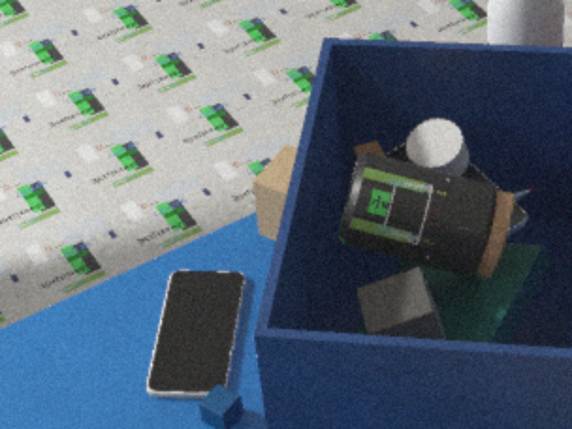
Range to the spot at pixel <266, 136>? approx. 3.11m
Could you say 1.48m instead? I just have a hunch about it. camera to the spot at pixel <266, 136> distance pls approx. 3.11m
